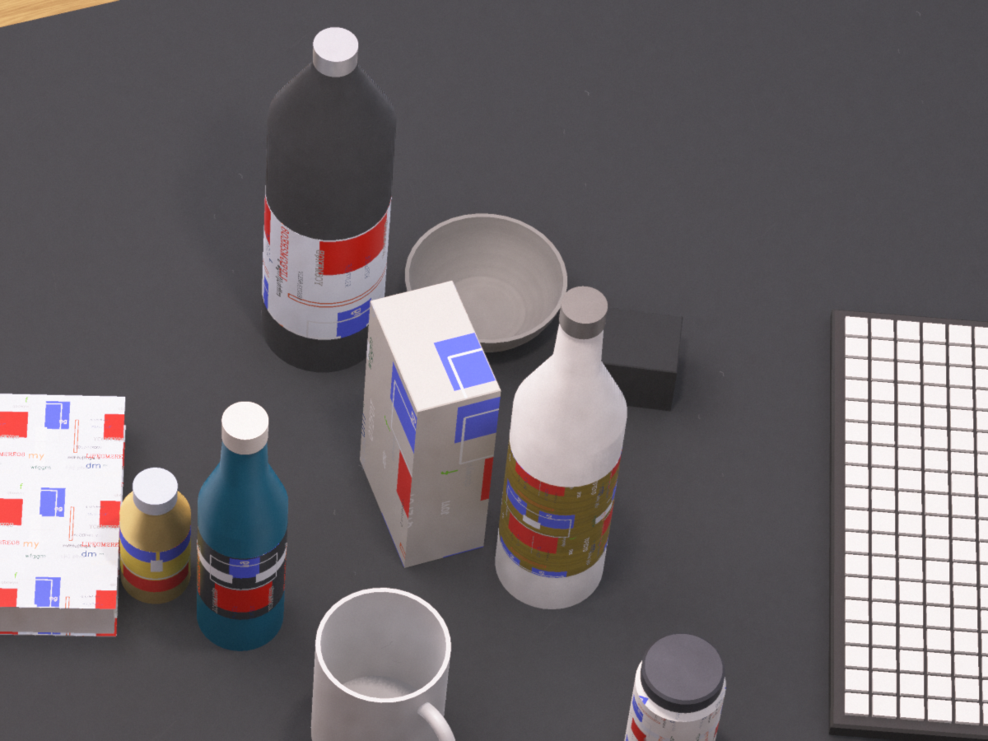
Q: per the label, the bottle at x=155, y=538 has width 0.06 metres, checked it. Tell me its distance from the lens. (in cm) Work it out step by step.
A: Physical size: about 6.0 cm (your figure)
Edges: (120, 535), (190, 535)
Size in pixels = 190 - 120 = 70 px
Focal length: about 4100 px
Depth = focal length * physical size / size in pixels = 4100 * 6.0 / 70 = 351.4 cm
